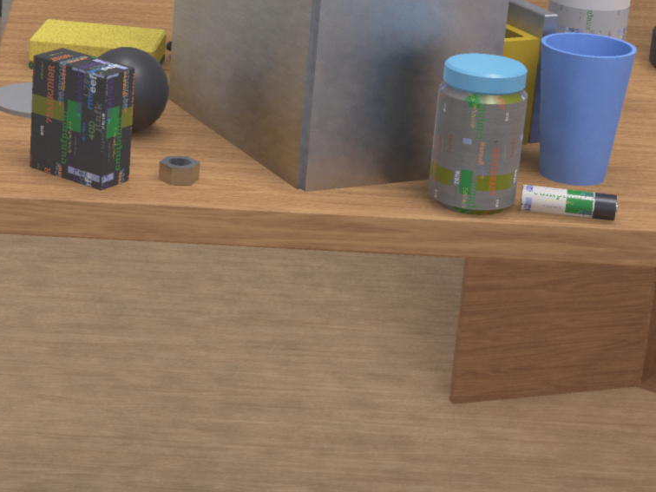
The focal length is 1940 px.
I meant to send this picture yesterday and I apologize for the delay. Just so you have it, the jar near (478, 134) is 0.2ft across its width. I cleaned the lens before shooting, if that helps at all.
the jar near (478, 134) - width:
0.2ft.
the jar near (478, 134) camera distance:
4.5ft.
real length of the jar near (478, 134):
0.4ft.
